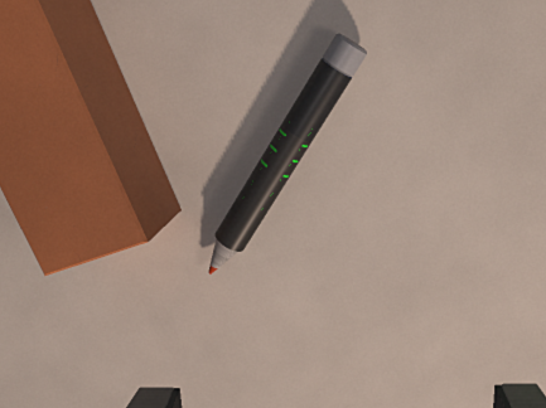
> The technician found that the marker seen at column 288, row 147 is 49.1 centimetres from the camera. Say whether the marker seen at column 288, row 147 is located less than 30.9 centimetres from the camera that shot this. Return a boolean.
false
